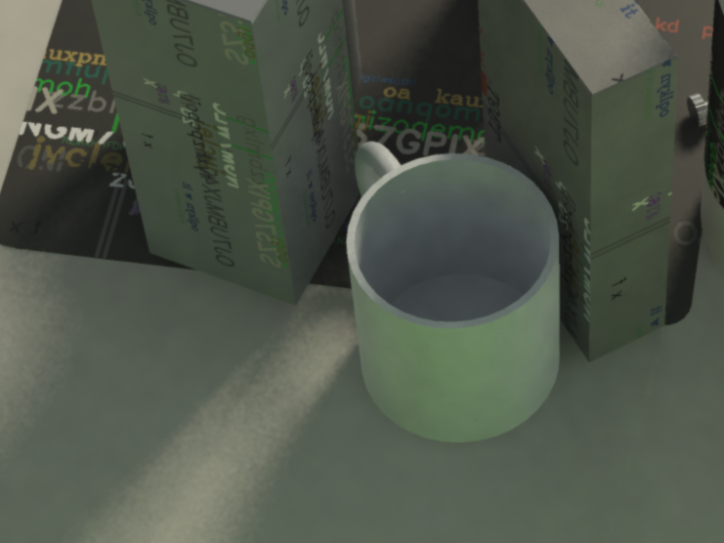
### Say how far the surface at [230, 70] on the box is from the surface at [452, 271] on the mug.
~16.8 centimeters

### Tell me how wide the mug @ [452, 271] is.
~8 centimeters

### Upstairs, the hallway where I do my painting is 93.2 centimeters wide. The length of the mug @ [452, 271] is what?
~11.8 centimeters

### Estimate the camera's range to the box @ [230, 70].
~100.7 centimeters

